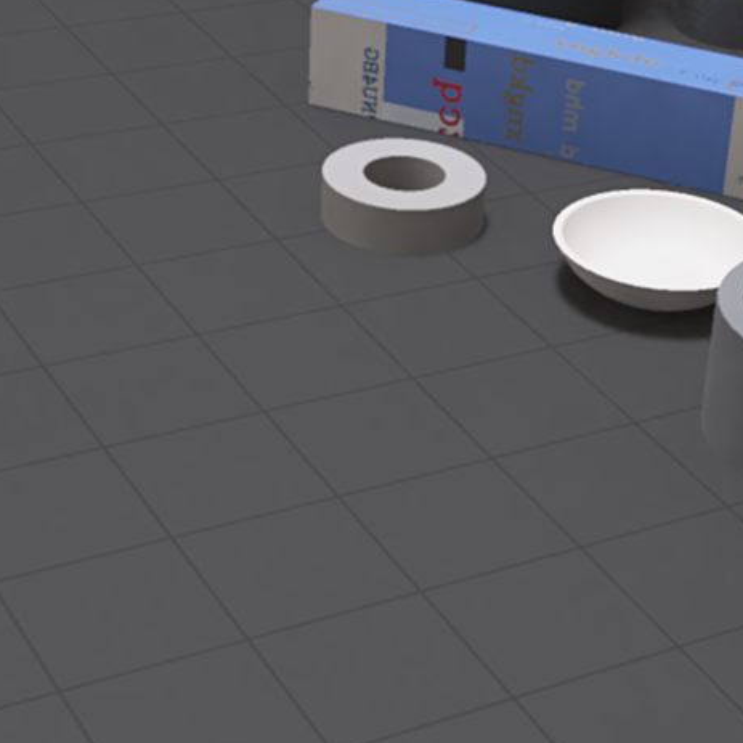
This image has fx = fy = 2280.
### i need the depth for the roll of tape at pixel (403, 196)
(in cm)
85.6 cm

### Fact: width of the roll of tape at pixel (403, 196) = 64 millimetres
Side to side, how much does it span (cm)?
6.4 cm

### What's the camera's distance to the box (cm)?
98.1 cm

